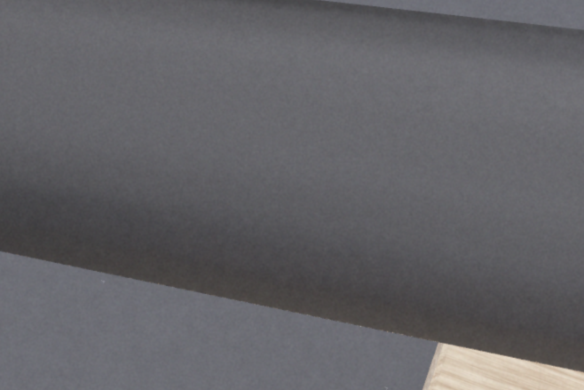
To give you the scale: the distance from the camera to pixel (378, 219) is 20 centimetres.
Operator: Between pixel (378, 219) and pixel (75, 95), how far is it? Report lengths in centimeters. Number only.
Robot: 4.7
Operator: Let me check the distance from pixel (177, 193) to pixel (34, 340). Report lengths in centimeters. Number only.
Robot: 95.1
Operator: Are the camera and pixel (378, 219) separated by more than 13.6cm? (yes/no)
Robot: Yes.
